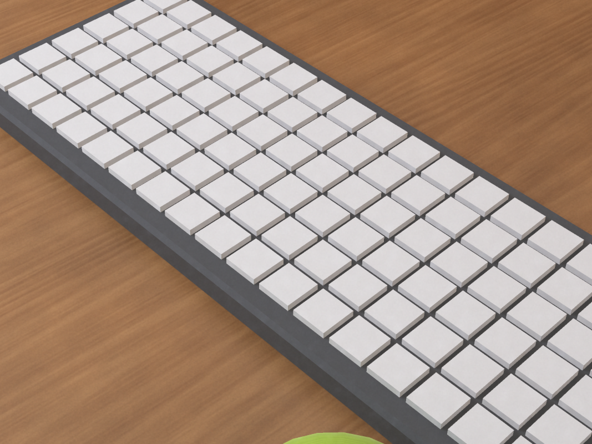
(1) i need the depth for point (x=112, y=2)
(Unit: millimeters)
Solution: 606 mm
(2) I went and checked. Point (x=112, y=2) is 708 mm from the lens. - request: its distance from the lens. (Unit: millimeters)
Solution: 708 mm
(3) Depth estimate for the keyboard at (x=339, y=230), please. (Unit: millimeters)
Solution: 531 mm
